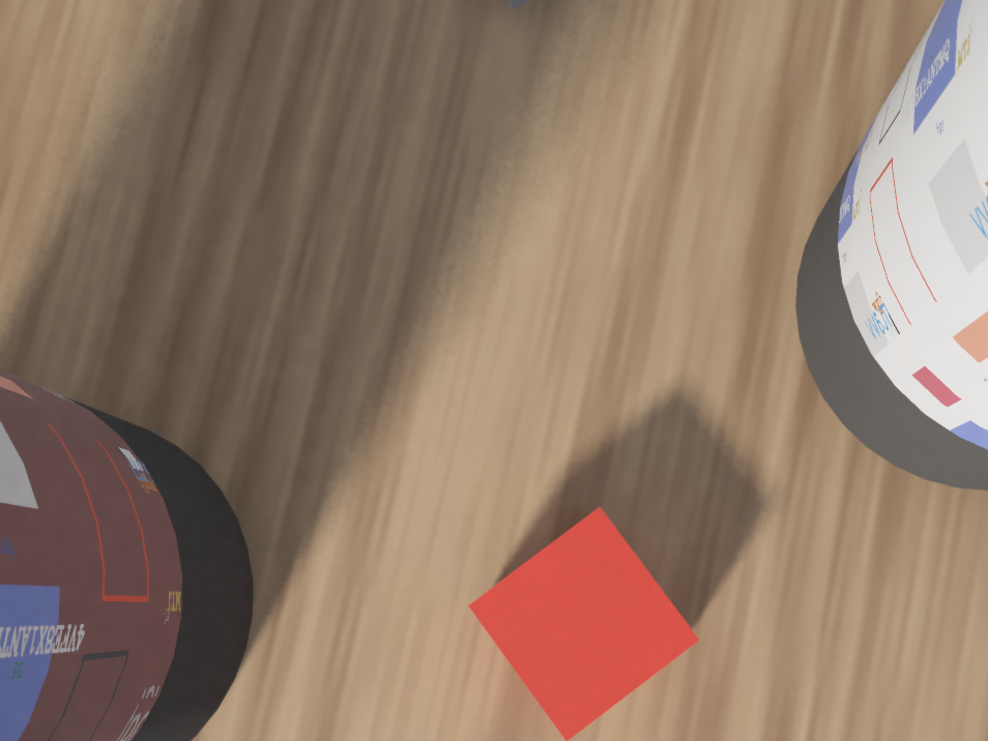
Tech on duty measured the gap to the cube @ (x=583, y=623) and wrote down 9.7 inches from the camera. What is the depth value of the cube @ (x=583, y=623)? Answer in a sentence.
The cube @ (x=583, y=623) is at a depth of 9.7 inches.
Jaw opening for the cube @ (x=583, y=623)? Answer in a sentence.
The physical width of the cube @ (x=583, y=623) comes out to 1.1 inches.
